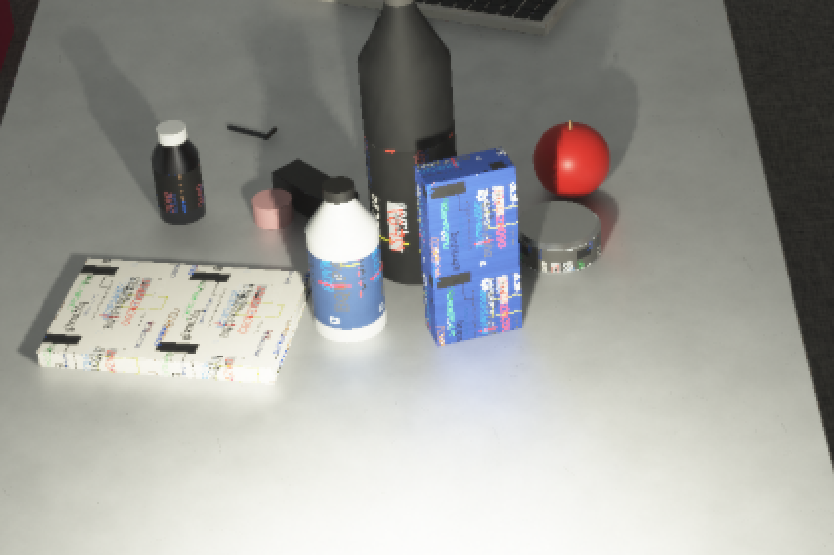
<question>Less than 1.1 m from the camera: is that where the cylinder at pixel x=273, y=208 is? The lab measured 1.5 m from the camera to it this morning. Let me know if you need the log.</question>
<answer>Nope.</answer>
